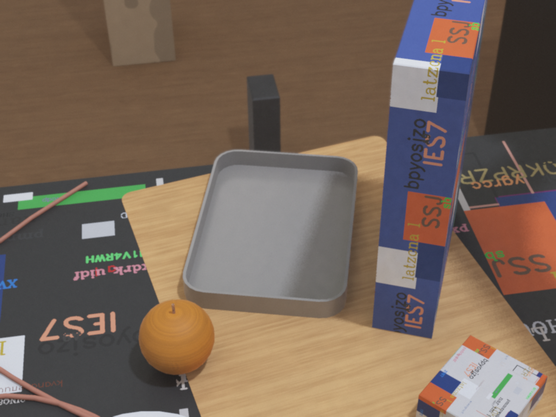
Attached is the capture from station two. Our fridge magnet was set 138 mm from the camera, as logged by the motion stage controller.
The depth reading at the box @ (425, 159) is 714 mm.
